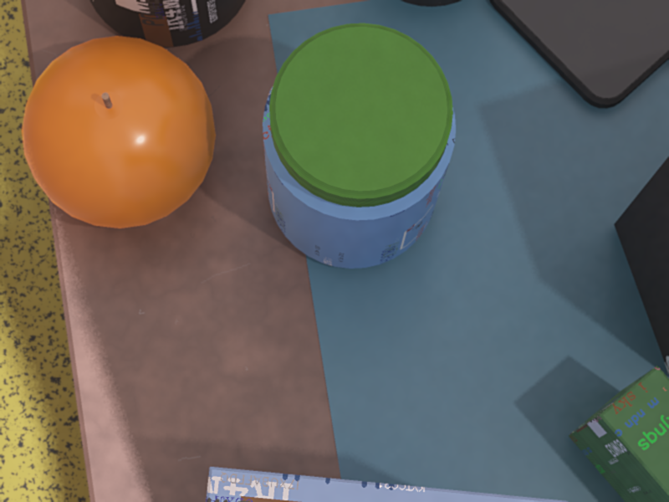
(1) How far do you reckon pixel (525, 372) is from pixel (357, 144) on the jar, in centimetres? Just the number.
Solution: 13.4
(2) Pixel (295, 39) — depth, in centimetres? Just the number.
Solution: 61.6
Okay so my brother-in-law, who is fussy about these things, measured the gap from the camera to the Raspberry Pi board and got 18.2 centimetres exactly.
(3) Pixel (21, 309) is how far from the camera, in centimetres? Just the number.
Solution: 121.9
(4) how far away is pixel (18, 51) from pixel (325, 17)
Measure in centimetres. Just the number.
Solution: 69.7
